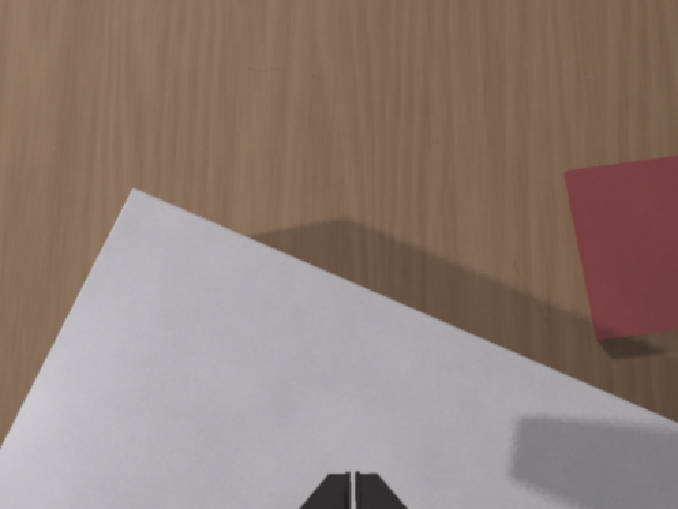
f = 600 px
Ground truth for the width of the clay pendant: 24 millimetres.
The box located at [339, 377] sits 186 millimetres from the camera.
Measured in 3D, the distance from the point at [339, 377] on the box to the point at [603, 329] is 147 millimetres.
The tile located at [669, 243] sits 274 millimetres from the camera.
